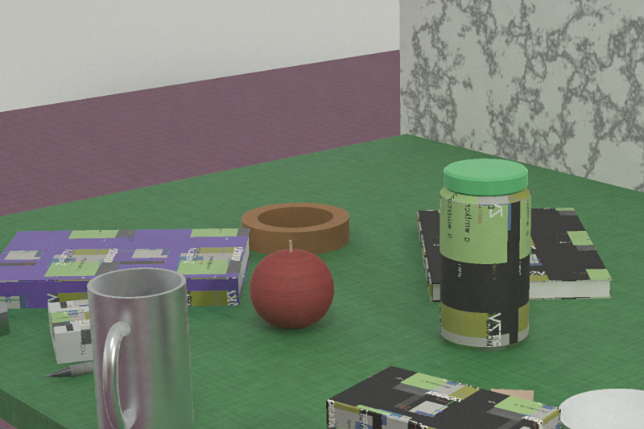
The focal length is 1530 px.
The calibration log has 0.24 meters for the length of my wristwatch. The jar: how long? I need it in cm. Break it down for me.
Depth ≈ 123.0 cm
Edges: (485, 158), (485, 350)
Size in pixels = 350 - 158 = 192 px
Real size = depth * size in pixels / focal length = 123.0 * 192 / 1530 = 15.4 cm
